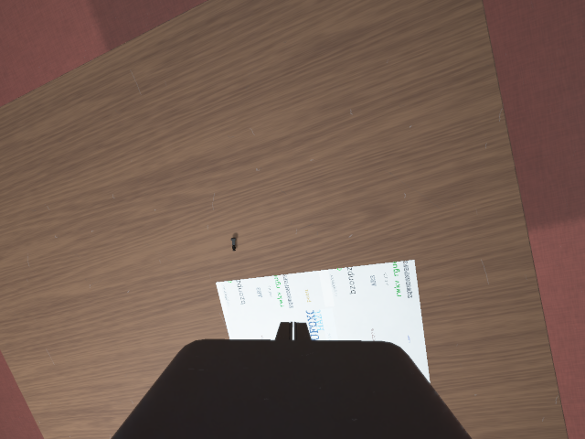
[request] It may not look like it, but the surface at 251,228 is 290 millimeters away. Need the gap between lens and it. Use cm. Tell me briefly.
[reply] Depth: 29 centimetres.
